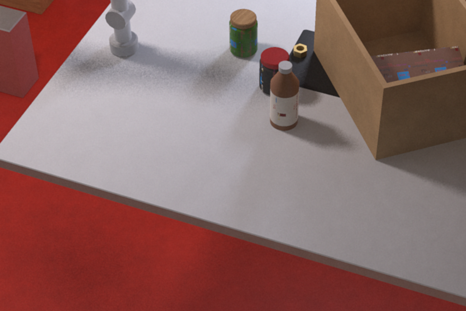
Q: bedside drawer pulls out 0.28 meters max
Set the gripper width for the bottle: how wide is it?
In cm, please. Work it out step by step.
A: Depth ~ 240.4 cm
Edge pixels: (270, 95), (298, 96)
Apparent size = sqrt((298 - 270)**2 + (96 - 95)**2) = 28 px
Focal length ~ 1060 px
Actual size = depth * apparent size / focal length = 240.4 * 28 / 1060 = 6.4 cm
